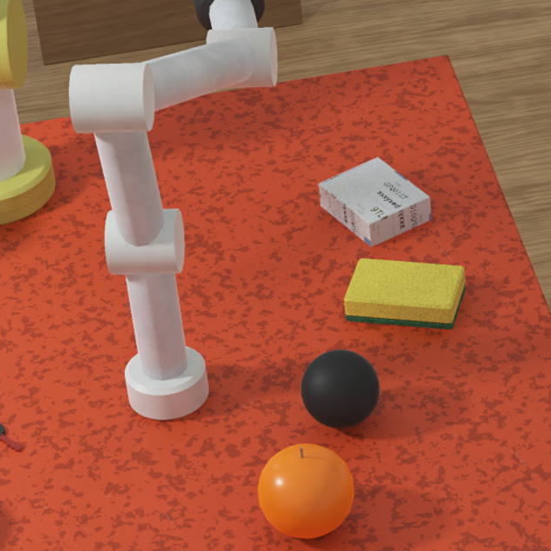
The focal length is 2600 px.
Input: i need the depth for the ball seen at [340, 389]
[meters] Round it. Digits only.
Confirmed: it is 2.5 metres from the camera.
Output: 2.5
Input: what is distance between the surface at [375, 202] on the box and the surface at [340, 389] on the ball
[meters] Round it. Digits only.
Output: 0.4
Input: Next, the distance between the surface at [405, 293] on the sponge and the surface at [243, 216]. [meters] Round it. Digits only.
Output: 0.3
